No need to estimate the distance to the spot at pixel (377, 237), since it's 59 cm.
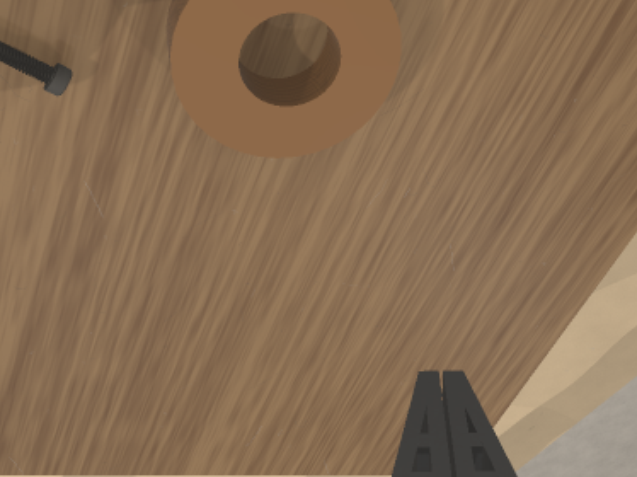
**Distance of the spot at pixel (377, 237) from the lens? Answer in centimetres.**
59 cm from the camera.

